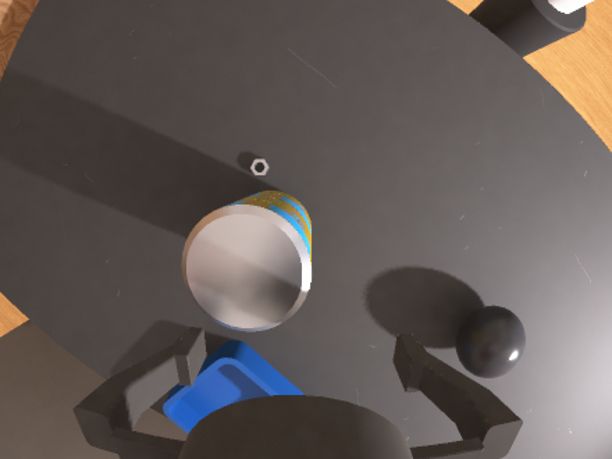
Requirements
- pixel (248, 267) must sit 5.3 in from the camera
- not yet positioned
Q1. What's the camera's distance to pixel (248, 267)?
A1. 6.2 in

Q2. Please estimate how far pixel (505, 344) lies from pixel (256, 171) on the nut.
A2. 9.7 in

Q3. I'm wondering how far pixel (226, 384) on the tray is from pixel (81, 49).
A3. 14.6 in

